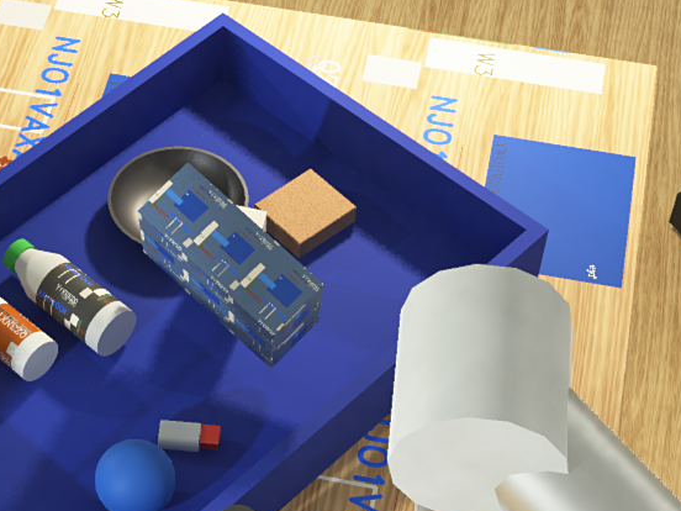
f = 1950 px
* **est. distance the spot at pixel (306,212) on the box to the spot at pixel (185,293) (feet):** 0.5
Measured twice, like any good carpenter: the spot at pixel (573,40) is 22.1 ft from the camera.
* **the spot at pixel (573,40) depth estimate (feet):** 22.1
